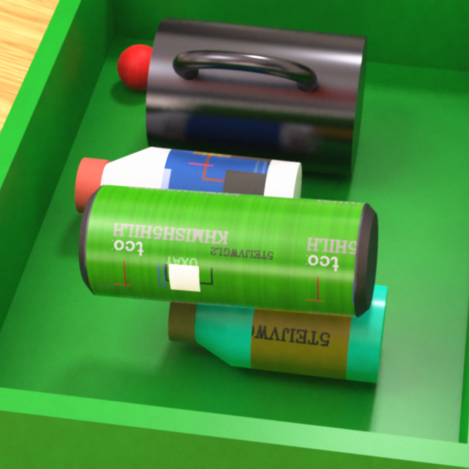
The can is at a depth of 66.8 cm.
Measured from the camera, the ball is 88.4 cm away.
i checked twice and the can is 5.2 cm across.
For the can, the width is 5.2 cm.
